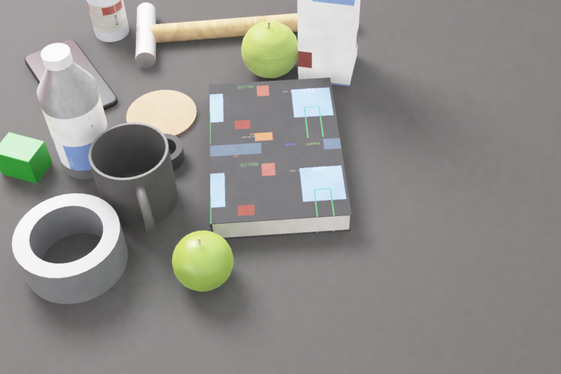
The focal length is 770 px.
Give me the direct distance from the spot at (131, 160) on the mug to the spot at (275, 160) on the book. 0.169m.
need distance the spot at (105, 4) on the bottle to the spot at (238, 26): 0.179m.
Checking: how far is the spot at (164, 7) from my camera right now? 1.138m.
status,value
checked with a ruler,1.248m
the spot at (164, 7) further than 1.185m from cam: Yes.
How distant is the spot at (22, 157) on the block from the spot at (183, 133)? 0.211m.
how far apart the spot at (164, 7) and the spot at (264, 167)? 0.417m.
